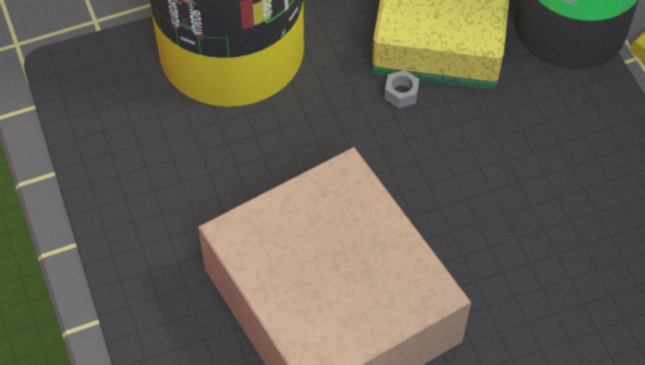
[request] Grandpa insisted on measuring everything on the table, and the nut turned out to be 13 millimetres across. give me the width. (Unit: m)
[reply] 0.013 meters.
